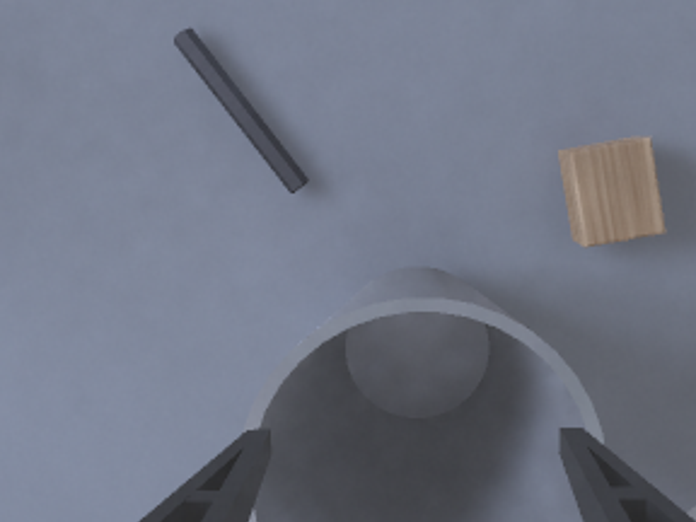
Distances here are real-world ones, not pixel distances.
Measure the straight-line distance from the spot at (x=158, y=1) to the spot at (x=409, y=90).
About 8.9 centimetres
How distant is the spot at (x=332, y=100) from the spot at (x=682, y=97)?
About 11.9 centimetres
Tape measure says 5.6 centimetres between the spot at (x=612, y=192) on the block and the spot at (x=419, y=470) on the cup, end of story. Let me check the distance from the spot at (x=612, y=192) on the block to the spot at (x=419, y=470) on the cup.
5.6 centimetres
